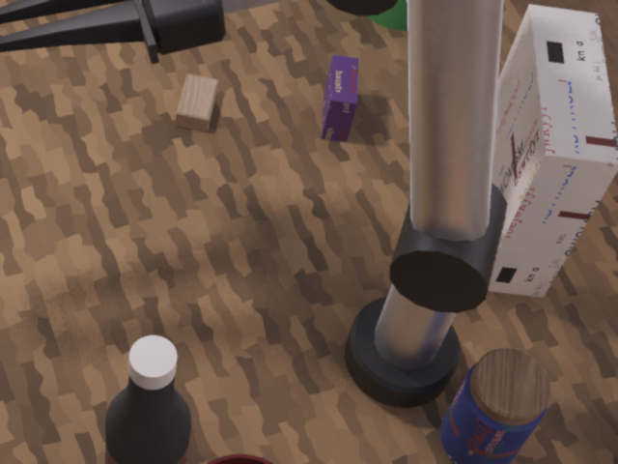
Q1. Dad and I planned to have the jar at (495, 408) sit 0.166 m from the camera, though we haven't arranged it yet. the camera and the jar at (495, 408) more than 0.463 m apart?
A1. yes

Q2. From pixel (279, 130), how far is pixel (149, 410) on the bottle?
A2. about 0.463 m

